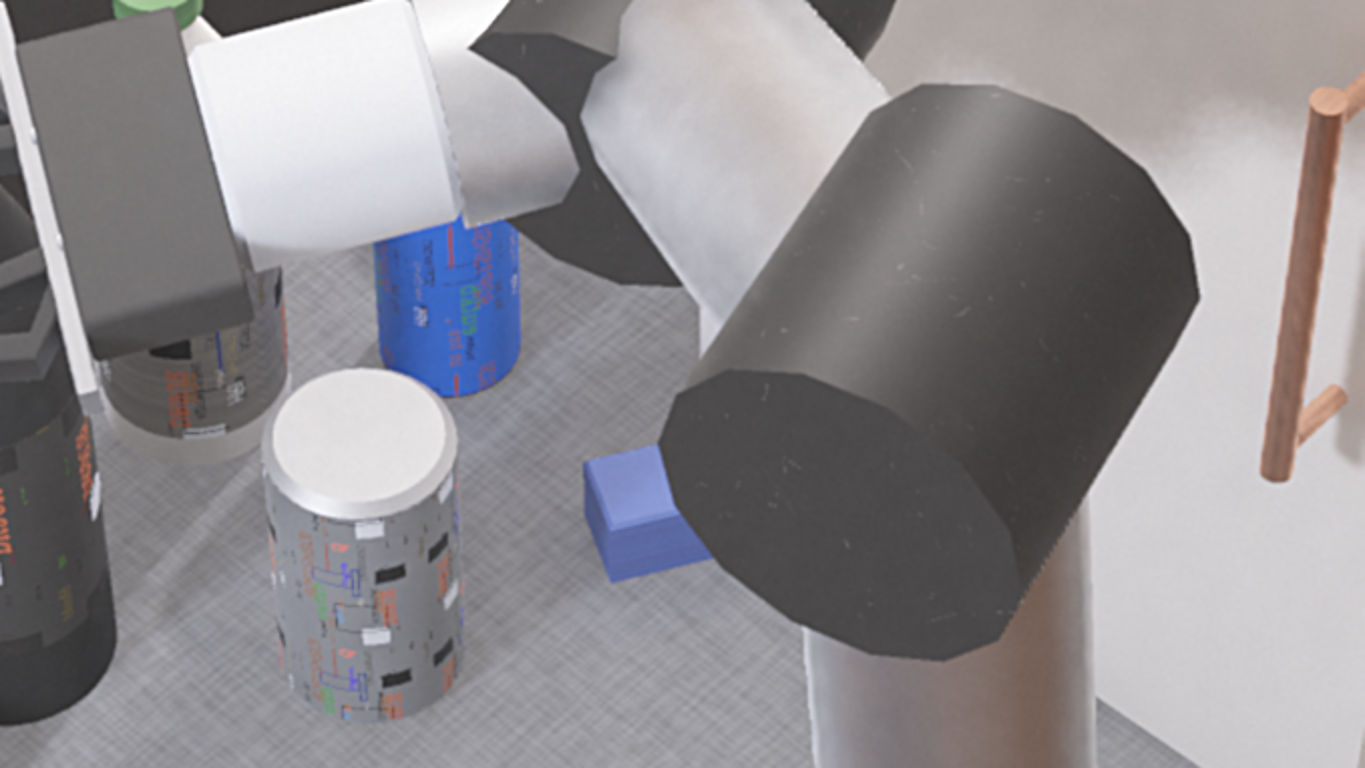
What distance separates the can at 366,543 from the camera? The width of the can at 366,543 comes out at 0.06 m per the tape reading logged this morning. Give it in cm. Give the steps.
True size ≈ 6.0 cm (given)
Edges: (273, 550), (461, 541)
Size in the image = √((461 − 273)² + (550 − 541)²) = 188 px
Focal length ≈ 5140 px
Depth = focal length × true size ÷ size in the image = 5140 × 6.0 ÷ 188 = 164.0 cm
